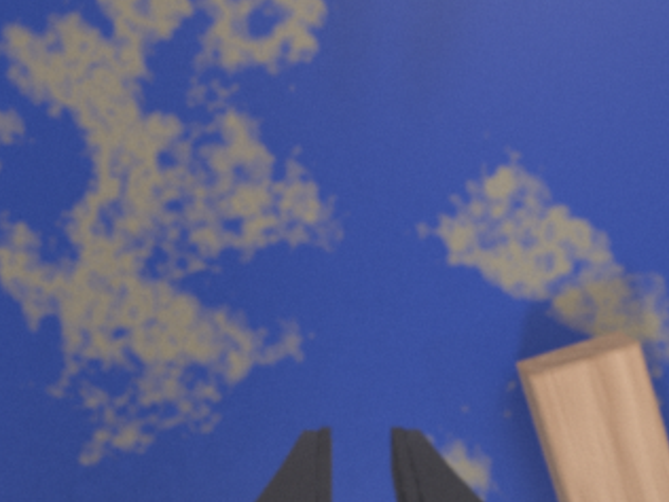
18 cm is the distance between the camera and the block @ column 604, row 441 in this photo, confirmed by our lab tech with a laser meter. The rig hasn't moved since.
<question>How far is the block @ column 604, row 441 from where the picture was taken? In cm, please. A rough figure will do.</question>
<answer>18 cm</answer>
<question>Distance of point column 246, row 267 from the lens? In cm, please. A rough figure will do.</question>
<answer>about 19 cm</answer>
